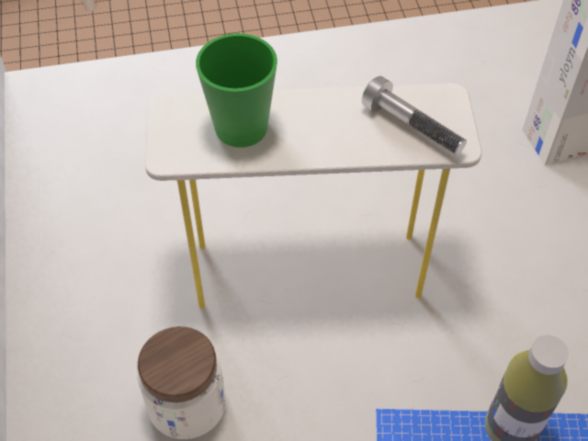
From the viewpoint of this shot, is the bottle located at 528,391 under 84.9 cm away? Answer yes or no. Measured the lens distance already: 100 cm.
No.
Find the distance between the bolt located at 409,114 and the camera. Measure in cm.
100.4 cm.
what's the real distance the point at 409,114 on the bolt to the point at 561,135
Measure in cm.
44.1 cm.
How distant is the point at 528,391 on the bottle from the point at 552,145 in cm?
49.4 cm.
